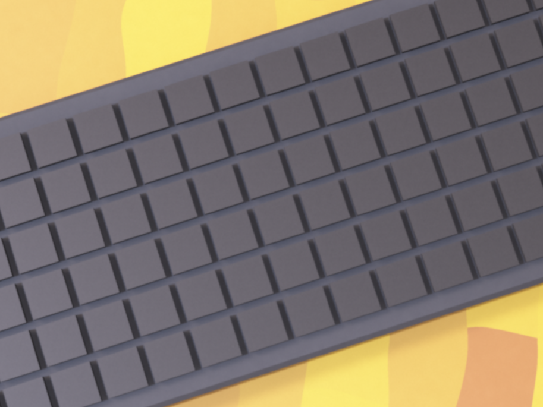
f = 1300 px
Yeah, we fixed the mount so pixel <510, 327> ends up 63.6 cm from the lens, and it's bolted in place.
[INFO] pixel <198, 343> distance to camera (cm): 61.5
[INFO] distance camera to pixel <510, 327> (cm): 63.6
